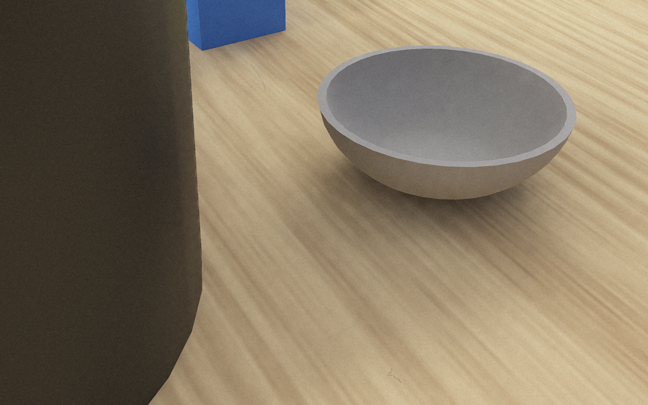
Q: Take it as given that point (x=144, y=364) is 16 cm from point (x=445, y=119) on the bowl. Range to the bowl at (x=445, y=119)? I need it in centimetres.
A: That's 29.9 cm.
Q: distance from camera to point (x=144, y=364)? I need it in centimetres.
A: 18.4 cm.
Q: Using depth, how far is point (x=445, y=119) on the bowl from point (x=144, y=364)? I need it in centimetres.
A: I'll go with the given 16 cm.
